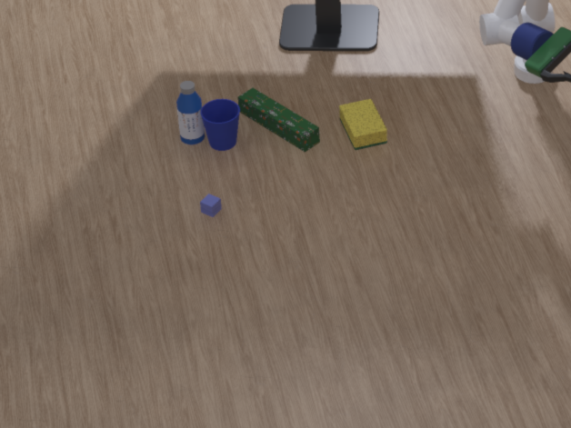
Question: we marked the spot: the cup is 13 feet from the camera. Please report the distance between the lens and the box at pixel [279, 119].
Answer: 13.2 feet

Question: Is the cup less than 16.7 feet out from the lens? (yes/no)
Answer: yes

